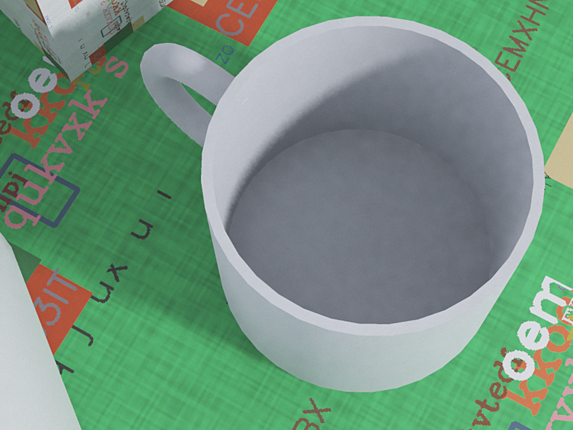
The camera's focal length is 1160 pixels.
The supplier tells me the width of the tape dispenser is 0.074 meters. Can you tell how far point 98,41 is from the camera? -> Approx. 0.394 meters
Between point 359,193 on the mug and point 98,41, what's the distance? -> Approx. 0.103 meters
